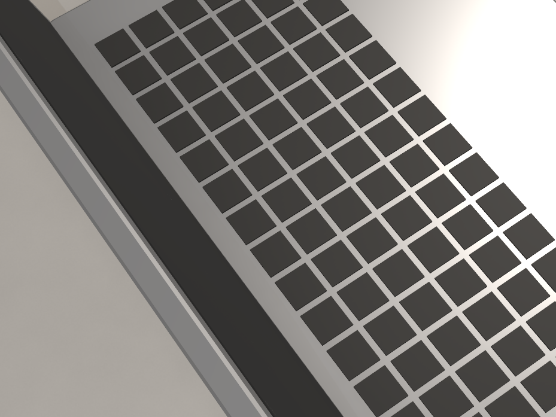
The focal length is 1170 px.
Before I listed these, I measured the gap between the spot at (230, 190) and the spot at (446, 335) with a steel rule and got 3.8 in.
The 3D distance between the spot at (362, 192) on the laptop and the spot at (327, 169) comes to 0.6 in.
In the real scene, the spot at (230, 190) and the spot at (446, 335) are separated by 3.8 in, point to point.
